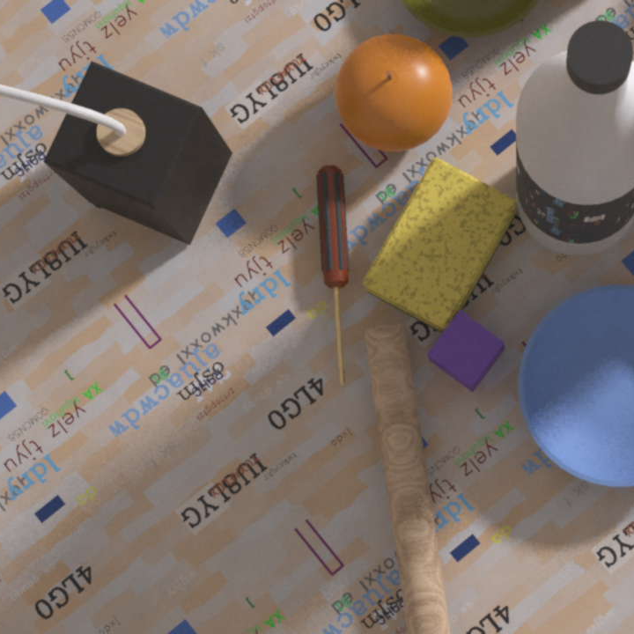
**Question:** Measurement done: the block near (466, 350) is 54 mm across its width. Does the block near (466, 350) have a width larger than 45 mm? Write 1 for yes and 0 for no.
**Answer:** 1

